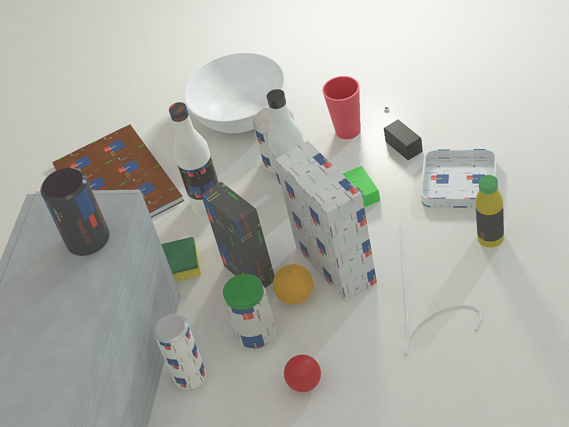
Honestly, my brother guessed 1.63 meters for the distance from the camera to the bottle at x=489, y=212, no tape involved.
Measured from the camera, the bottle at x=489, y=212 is 1.74 meters away.
